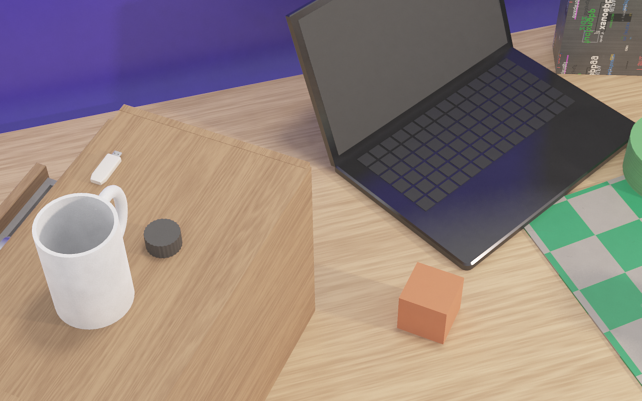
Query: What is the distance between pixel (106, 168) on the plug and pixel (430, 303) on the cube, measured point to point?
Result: Approx. 346 mm.
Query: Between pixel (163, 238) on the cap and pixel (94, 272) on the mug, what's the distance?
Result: Approx. 102 mm.
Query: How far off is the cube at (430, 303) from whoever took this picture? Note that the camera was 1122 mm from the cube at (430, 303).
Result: 1122 mm.
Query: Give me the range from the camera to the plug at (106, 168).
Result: Approx. 1015 mm.
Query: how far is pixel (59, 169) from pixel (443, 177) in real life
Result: Approx. 450 mm.
